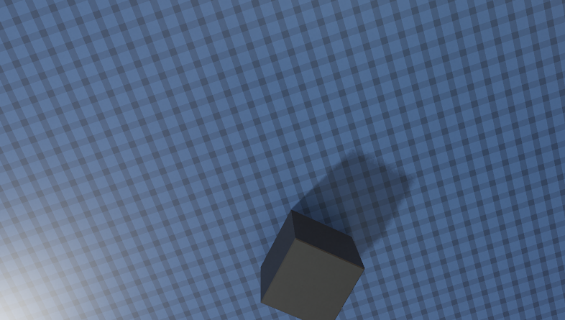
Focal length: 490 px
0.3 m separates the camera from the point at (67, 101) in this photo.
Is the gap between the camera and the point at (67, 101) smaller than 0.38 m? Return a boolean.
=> true
